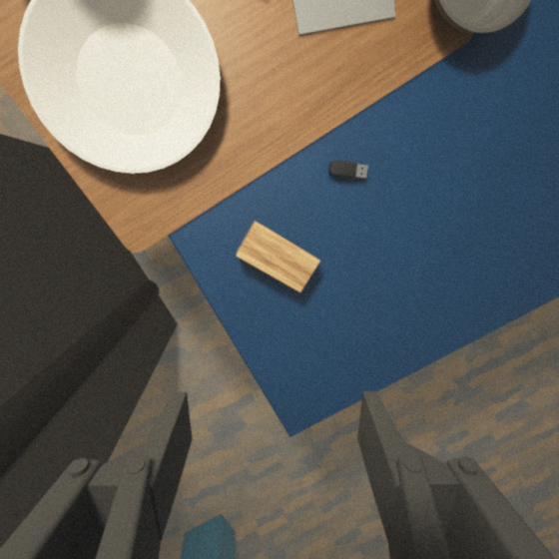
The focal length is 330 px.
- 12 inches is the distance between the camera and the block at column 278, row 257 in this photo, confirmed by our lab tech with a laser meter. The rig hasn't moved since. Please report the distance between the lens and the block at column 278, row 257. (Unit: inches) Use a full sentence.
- The distance from the camera to the block at column 278, row 257 is 12 inches.
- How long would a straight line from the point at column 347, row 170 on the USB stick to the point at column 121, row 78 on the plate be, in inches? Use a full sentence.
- The distance from the point at column 347, row 170 on the USB stick to the point at column 121, row 78 on the plate is 8.3 inches.
